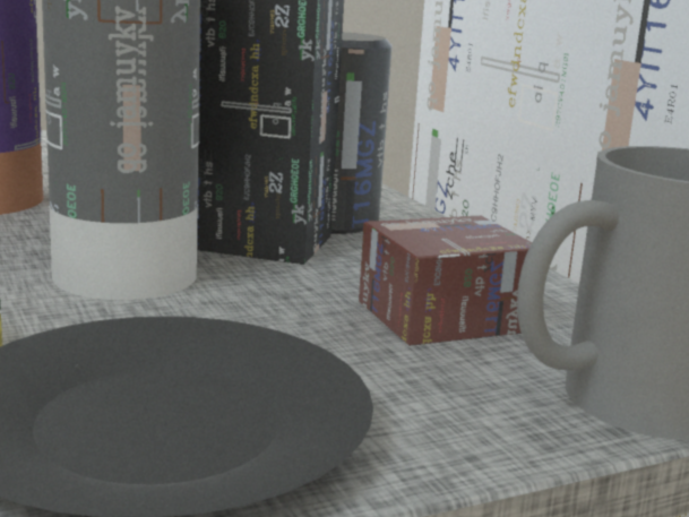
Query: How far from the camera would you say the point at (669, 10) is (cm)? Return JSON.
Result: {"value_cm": 70.6}
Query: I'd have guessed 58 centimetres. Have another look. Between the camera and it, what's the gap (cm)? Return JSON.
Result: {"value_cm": 70.6}
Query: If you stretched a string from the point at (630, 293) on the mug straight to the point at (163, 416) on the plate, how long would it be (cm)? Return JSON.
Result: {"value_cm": 18.3}
